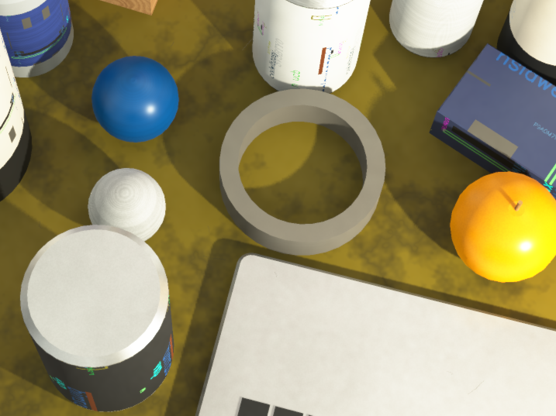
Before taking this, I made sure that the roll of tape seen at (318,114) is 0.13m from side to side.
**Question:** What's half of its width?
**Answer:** 0.065m

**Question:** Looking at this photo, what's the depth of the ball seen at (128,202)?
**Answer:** 1.023m

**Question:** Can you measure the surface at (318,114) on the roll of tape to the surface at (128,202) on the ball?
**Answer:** 0.18m

